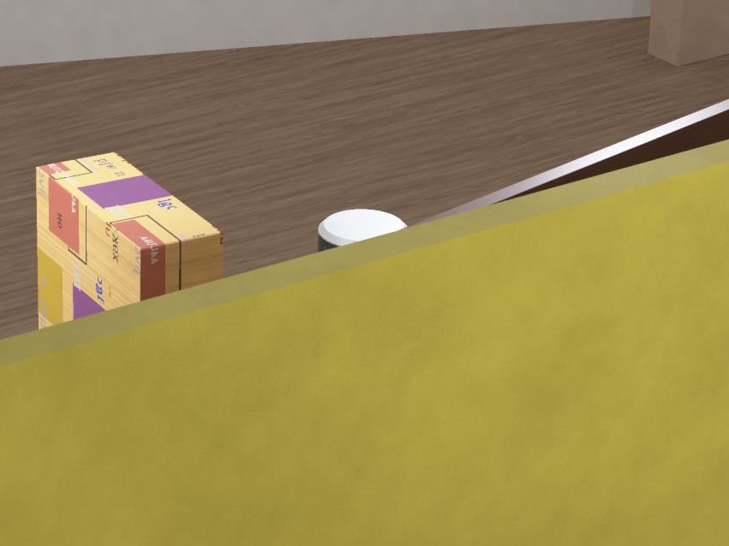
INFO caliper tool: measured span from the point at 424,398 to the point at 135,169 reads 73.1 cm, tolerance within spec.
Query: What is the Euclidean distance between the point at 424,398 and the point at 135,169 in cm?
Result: 73.1 cm
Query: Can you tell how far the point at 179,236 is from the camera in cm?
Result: ~188.8 cm
